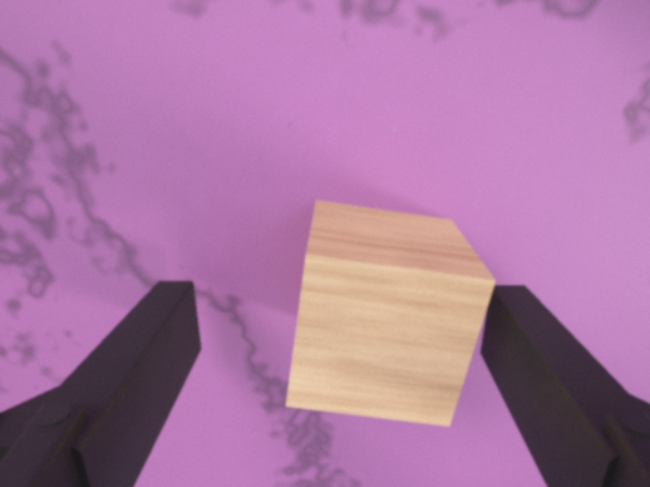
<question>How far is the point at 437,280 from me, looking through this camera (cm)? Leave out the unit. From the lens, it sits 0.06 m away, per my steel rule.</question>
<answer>6</answer>
